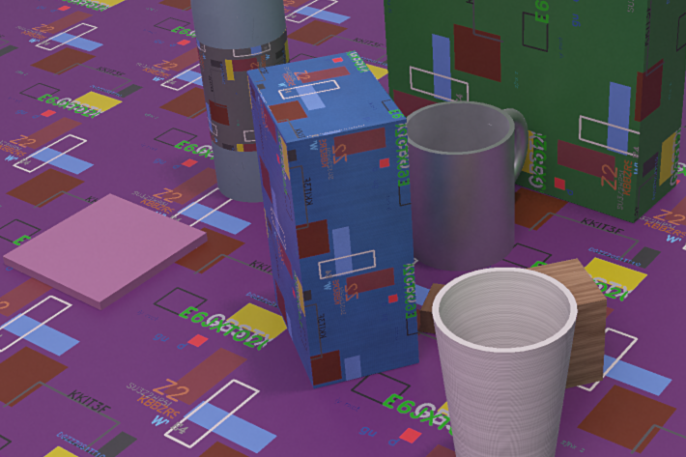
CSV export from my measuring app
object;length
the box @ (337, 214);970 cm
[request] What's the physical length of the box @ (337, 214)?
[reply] Roughly 17.8 cm. The 970 cm figure must have the wrong number or unit.
